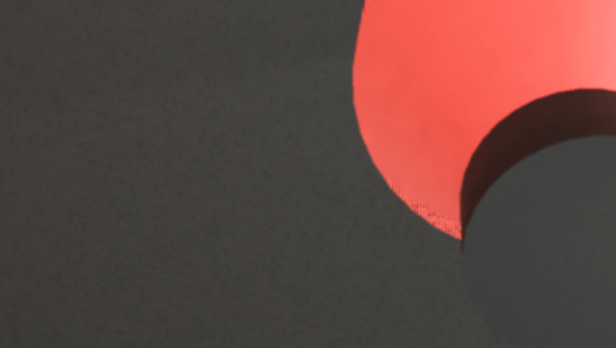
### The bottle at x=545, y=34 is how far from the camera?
The bottle at x=545, y=34 sits 5.1 inches from the camera.

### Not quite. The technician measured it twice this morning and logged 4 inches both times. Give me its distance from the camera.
The z-distance from the camera to the bottle at x=545, y=34 is 4 inches.

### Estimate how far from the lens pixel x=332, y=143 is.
The z-distance from the camera to pixel x=332, y=143 is 9 inches.

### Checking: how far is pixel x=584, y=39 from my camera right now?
The depth of pixel x=584, y=39 is 4 inches.

